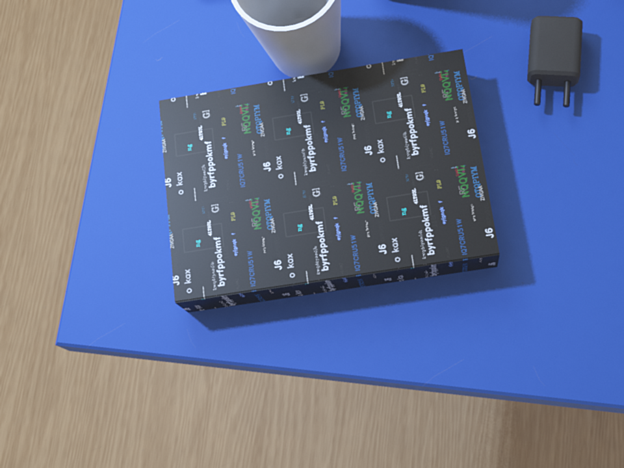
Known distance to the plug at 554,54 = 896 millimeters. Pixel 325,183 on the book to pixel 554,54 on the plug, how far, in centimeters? 24.5 cm.
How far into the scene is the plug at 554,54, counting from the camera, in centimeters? 89.6 cm.
